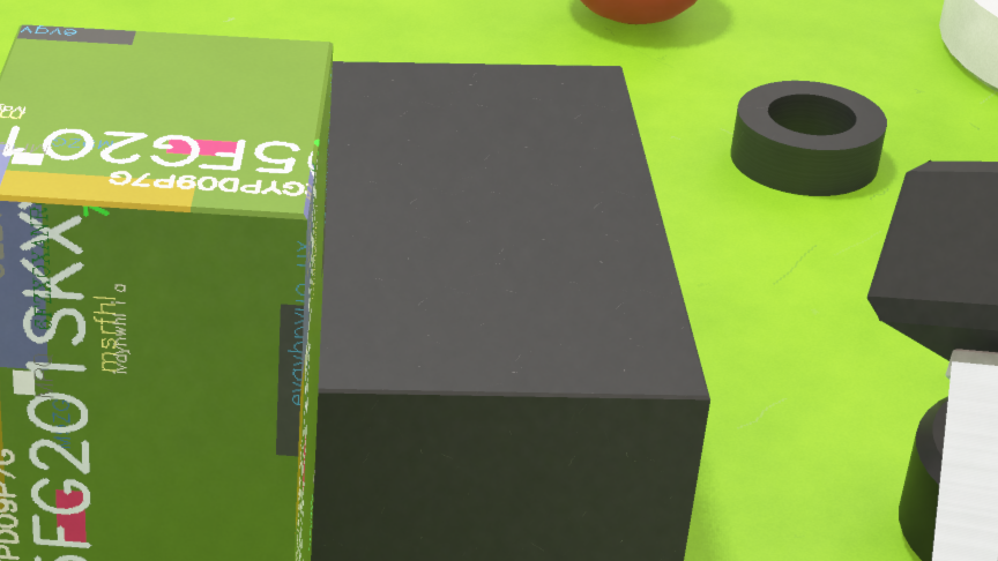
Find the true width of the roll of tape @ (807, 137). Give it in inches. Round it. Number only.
2
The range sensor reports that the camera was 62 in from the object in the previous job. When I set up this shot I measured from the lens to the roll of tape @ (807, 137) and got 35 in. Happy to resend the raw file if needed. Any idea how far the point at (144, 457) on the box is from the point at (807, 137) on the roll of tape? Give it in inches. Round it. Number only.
19
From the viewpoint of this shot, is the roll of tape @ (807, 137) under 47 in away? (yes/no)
yes
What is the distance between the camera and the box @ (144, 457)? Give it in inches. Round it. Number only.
19
